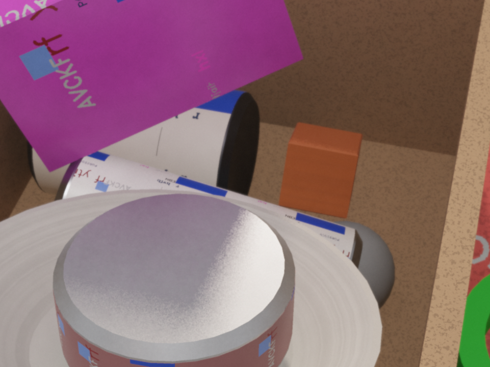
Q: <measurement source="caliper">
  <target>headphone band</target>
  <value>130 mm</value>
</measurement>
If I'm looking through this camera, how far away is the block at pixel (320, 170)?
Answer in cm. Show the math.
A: True size ≈ 3.2 cm
Endpoints: (285, 163), (354, 176)
Size in pixels = √((354 - 285)² + (176 - 163)²) = 70 px
Focal length ≈ 1000 px
Depth = focal length · true size / size in pixels = 1000 · 3.2 / 70 = 45.7 cm
